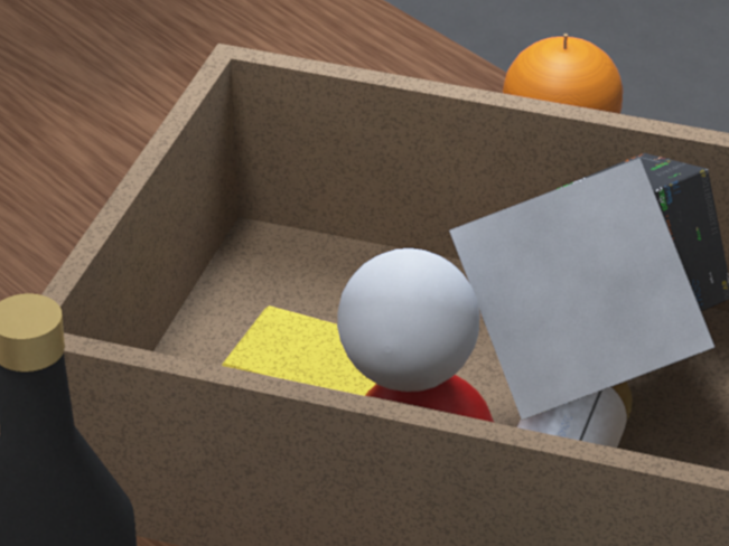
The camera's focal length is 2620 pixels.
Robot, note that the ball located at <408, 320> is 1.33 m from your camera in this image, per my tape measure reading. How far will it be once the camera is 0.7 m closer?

0.63 m

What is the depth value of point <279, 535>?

1.374 m

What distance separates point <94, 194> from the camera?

1.662 m

